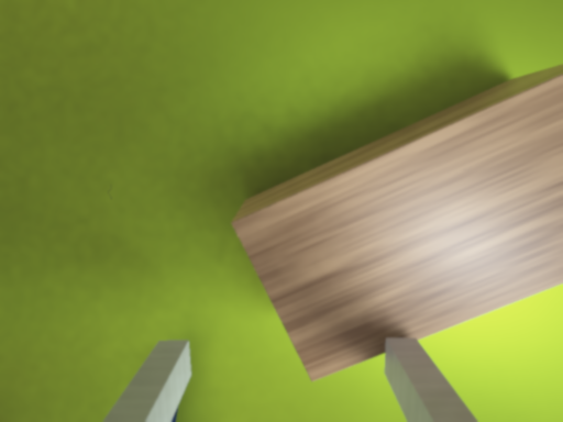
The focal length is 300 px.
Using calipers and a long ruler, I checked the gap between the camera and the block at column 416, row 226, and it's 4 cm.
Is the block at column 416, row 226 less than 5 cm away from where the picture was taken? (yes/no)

Yes

